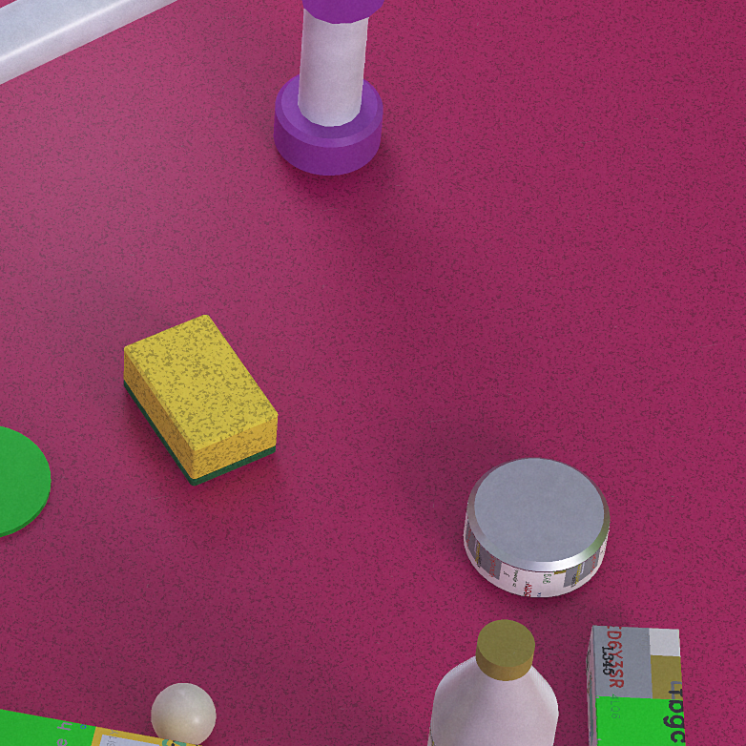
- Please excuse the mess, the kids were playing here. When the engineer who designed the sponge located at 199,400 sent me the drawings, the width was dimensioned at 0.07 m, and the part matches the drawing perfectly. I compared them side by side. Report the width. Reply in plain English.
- 0.07 m
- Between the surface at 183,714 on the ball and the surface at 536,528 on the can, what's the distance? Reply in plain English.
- I get 0.26 m.
